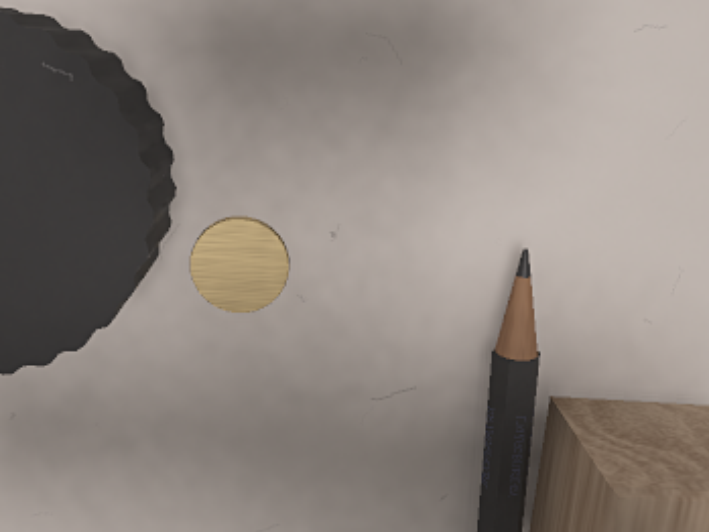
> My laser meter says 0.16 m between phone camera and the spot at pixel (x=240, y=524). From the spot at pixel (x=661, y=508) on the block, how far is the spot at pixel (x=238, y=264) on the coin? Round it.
It comes to 0.08 m.
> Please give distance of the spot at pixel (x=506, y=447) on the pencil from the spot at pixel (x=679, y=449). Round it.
Straight line: 0.03 m.
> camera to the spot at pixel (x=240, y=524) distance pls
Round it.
That's 0.16 m.
